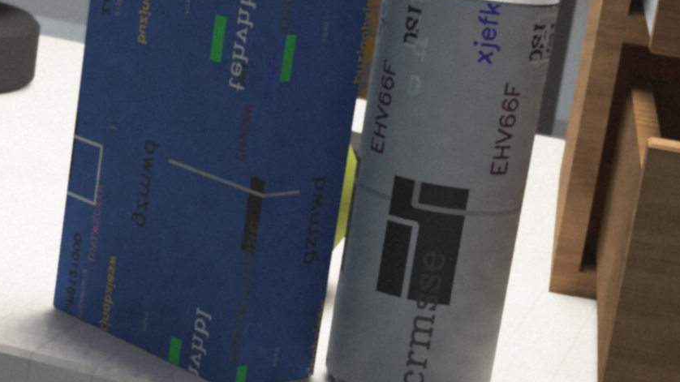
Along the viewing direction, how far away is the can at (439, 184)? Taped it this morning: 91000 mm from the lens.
I think there's been a mix-up: it looks like 552 mm, not 91000 mm.

